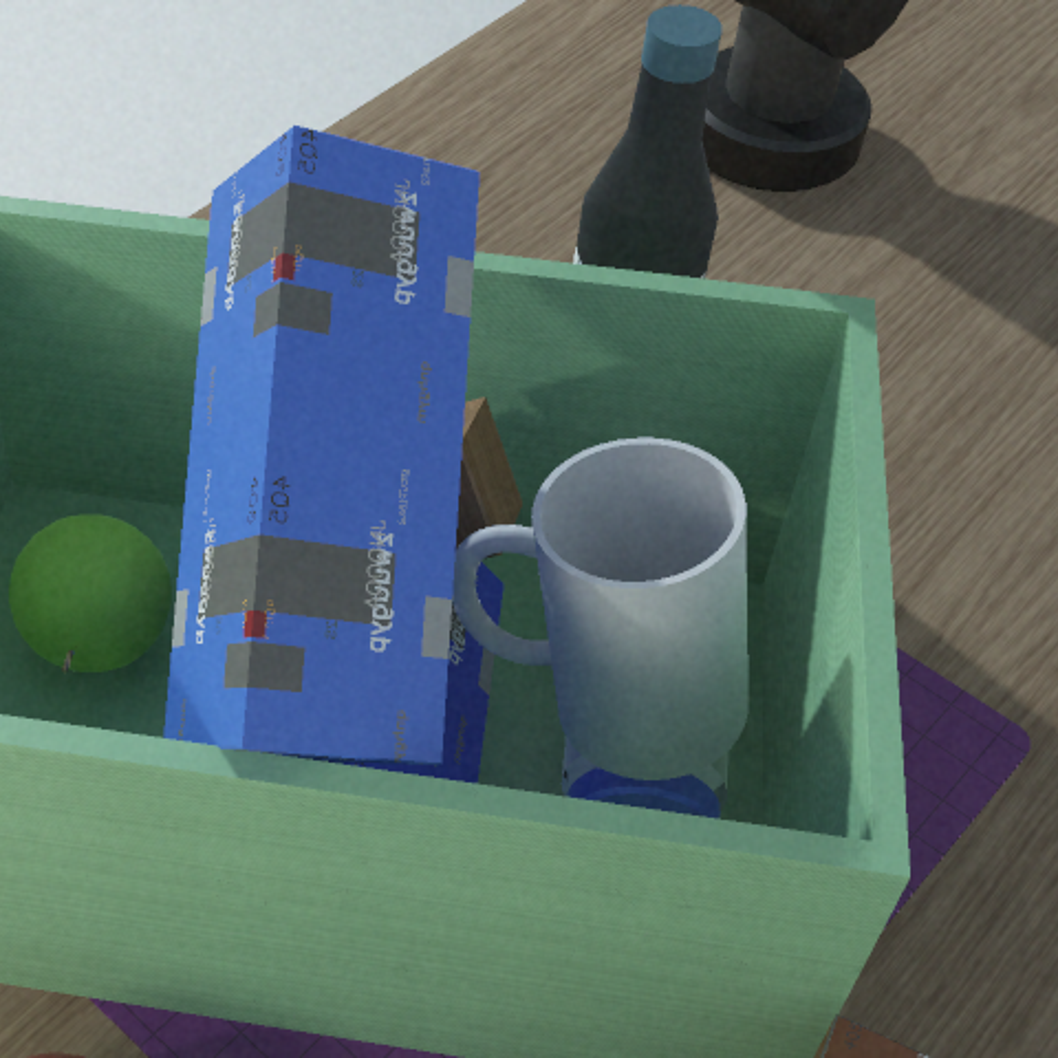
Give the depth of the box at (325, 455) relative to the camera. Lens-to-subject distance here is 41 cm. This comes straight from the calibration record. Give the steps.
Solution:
Distance ≈ 41.0 cm (given)
So the depth is 41.0 cm.
